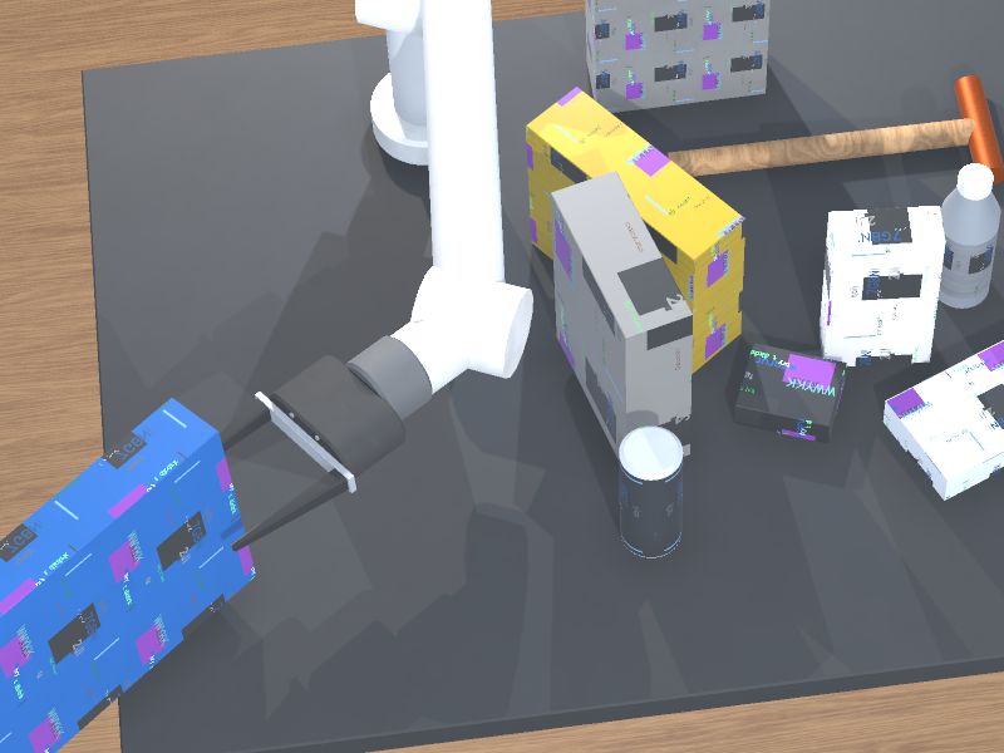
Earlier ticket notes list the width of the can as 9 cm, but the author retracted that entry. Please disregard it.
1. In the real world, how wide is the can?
5 cm
